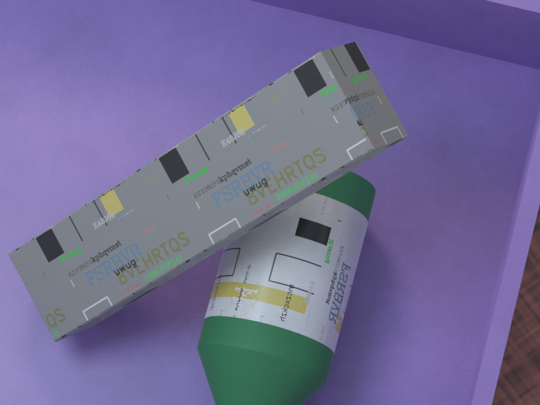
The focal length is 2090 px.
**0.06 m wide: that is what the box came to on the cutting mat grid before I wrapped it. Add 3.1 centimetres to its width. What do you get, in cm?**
9.1 centimetres.

